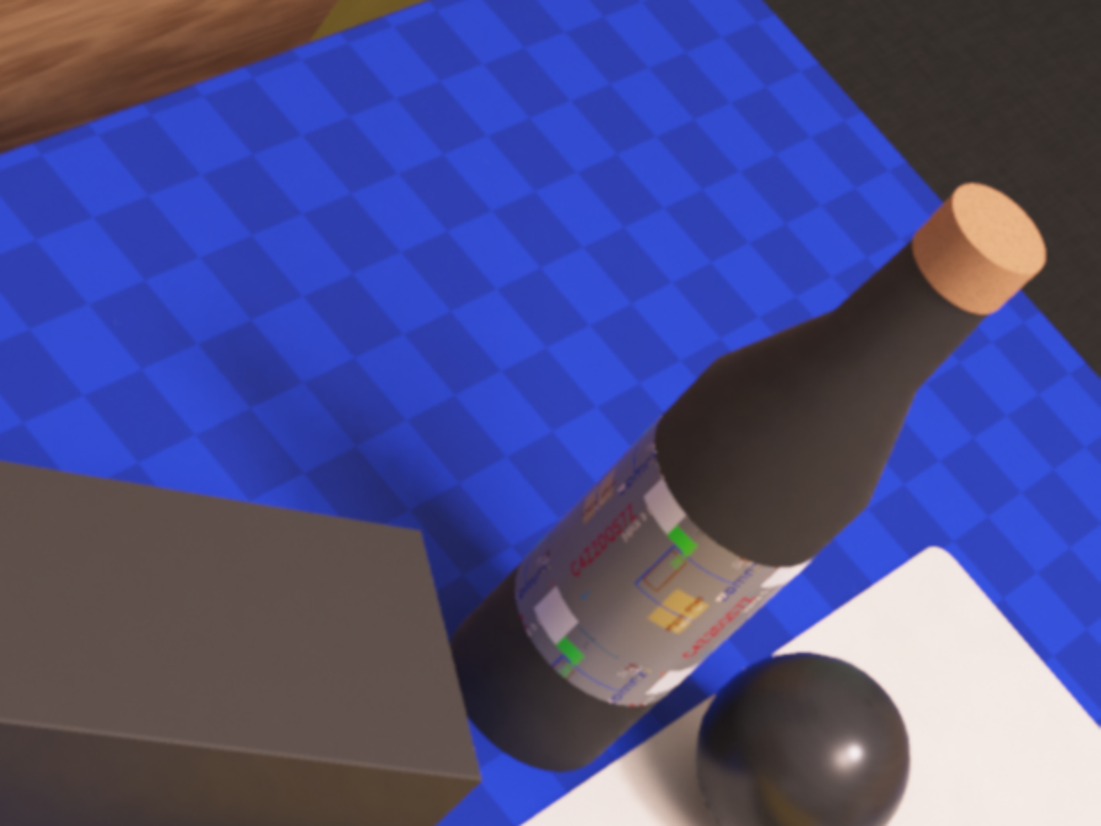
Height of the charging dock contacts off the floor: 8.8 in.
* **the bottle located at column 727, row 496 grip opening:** 2 in
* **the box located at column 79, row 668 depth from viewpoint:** 31 in
